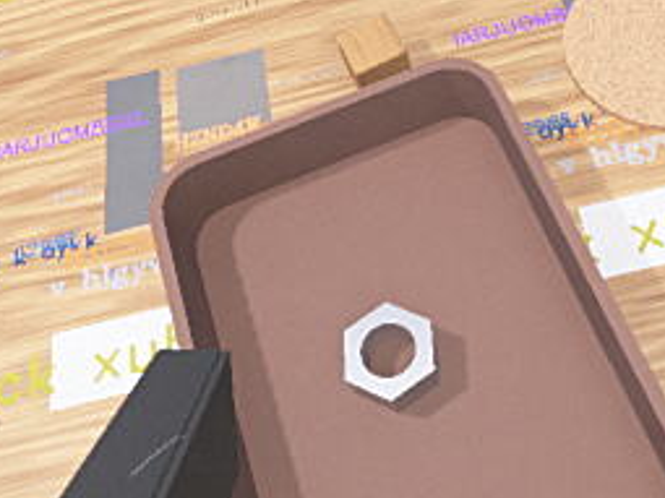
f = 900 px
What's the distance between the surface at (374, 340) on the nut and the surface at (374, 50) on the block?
~0.127 m.
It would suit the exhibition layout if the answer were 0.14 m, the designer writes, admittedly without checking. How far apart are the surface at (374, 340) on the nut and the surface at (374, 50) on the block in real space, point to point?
~0.127 m.
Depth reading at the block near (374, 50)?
~0.386 m.
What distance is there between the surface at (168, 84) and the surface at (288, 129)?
~0.101 m.
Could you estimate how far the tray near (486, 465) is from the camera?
~0.323 m.
